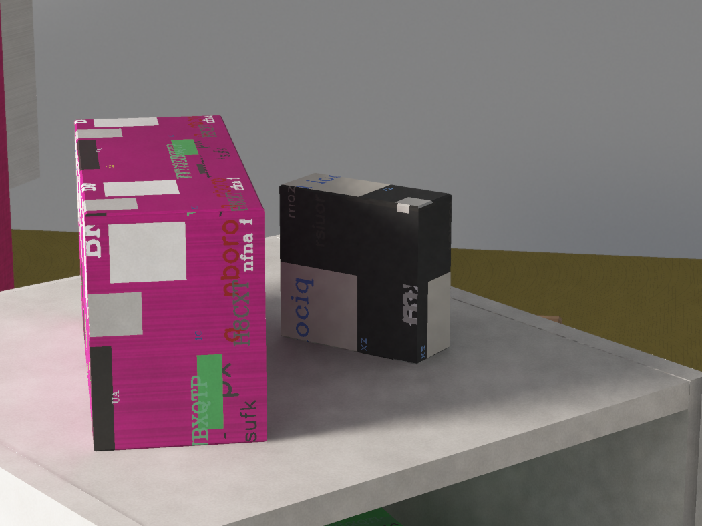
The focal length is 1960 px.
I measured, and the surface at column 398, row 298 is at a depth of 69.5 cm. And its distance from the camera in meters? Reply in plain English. The camera is separated from the surface at column 398, row 298 by 0.695 metres.
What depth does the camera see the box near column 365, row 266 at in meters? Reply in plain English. The distance between the lens and the box near column 365, row 266 is 0.7 metres.
